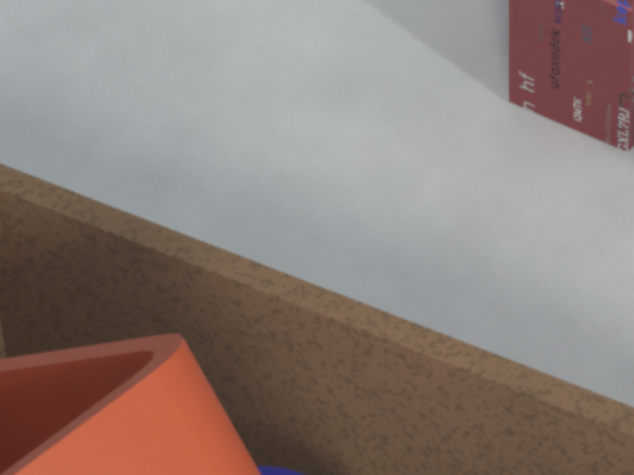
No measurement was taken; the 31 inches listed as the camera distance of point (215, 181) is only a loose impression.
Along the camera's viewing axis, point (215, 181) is 36.3 inches out.
